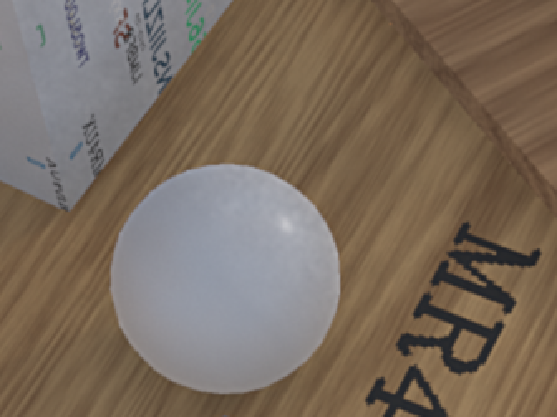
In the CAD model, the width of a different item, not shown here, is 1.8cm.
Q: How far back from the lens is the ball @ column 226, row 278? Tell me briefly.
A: The depth of the ball @ column 226, row 278 is 29.6cm.
